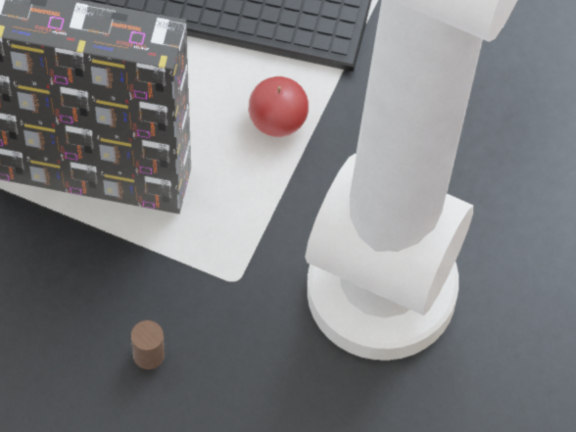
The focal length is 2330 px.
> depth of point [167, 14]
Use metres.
2.32 m
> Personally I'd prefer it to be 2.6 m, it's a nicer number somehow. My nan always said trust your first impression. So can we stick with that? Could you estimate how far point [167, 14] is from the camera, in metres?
2.32 m
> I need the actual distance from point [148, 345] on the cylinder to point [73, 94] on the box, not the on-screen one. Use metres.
0.24 m
